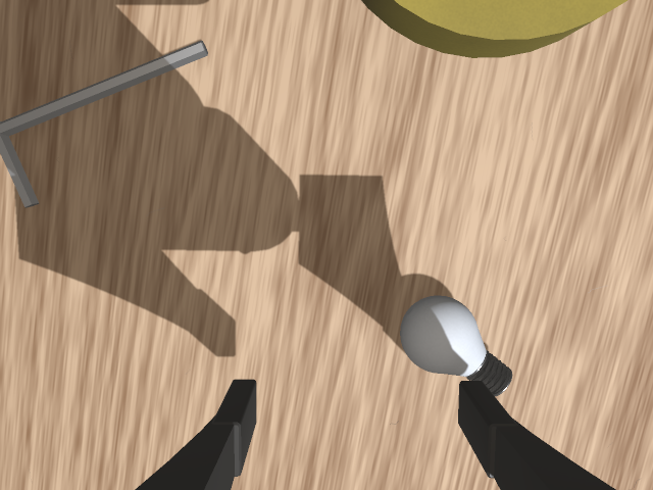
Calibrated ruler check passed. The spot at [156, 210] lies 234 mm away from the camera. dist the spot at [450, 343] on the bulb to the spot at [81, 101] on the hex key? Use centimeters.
18.8 cm

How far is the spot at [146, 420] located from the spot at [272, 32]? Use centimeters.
19.1 cm

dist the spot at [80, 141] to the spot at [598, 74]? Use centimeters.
23.1 cm

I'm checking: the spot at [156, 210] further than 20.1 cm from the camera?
yes

